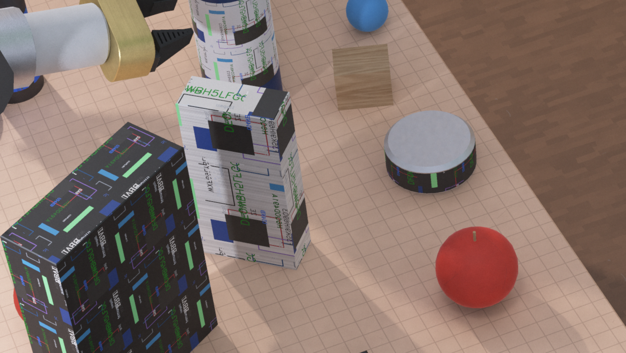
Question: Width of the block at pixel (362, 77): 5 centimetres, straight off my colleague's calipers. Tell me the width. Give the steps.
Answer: True size = 5.0 cm (given)
There's nothing to calculate: the width is 5.0 cm.
